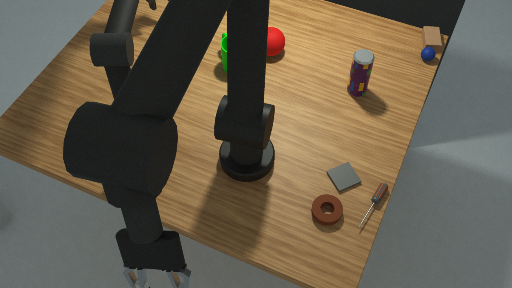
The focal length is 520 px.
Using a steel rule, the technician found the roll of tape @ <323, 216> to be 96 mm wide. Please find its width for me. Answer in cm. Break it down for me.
True span ≈ 9.6 cm (from the question)
So the width is 9.6 cm.
